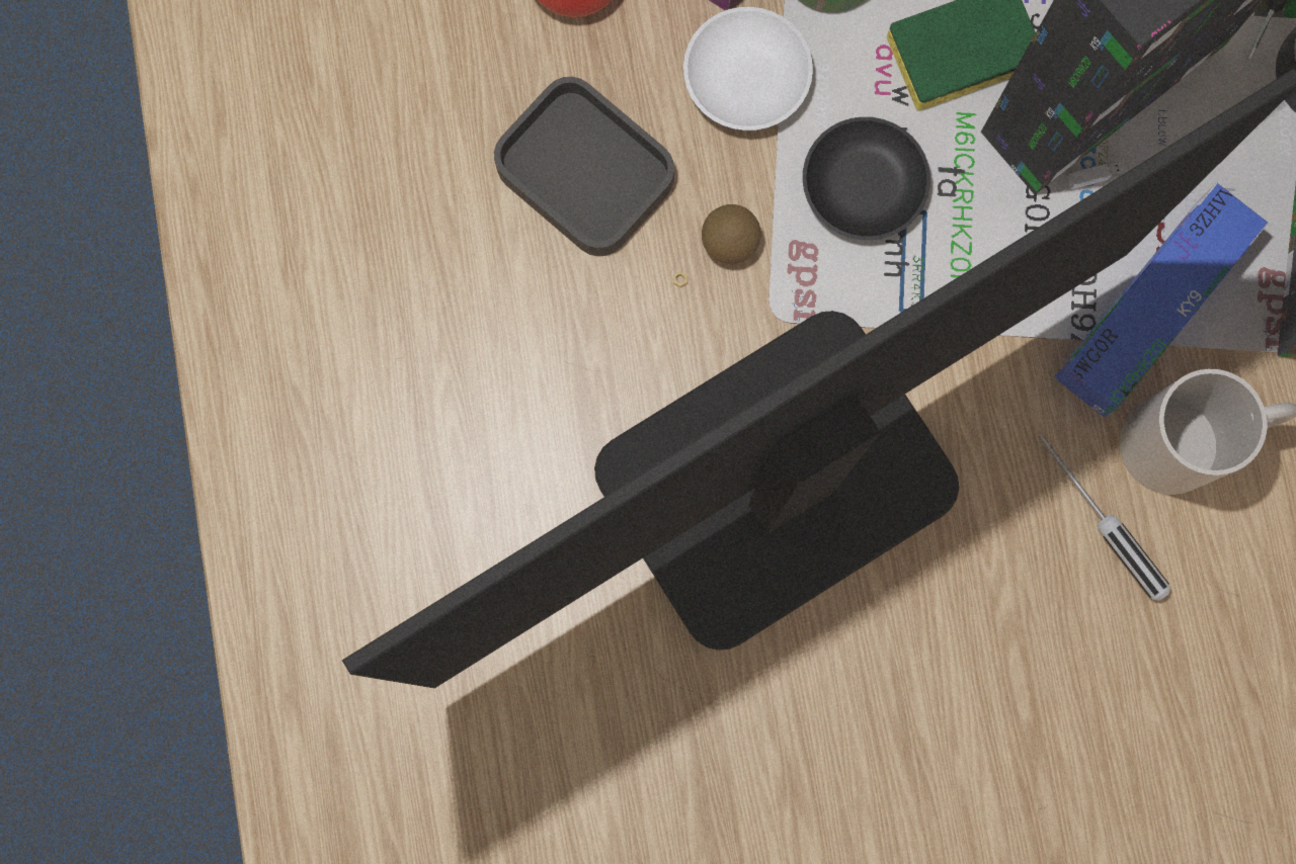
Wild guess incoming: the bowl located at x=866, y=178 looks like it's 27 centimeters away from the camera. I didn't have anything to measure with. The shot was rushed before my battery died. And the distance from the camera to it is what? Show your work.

Real size ≈ 9.2 cm
Edges: (802, 172), (929, 184)
Size in pixels = √((929 − 802)² + (184 − 172)²) = 128 px
Focal length ≈ 1820 px
Depth = focal length × real size / size in pixels = 1820 × 9.2 / 128 = 130.8 cm
